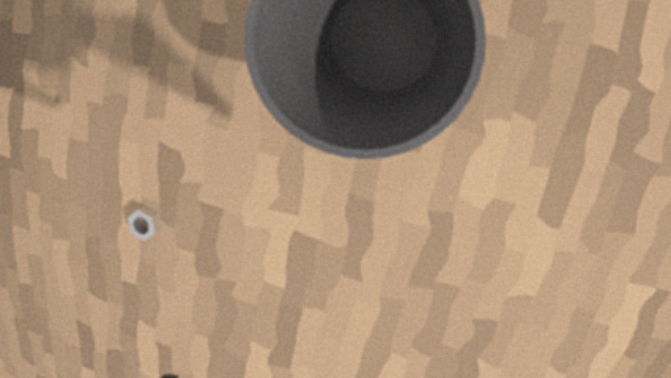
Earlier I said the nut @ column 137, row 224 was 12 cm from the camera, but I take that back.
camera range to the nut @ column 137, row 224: 26.6 cm.
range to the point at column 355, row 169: 23.8 cm.
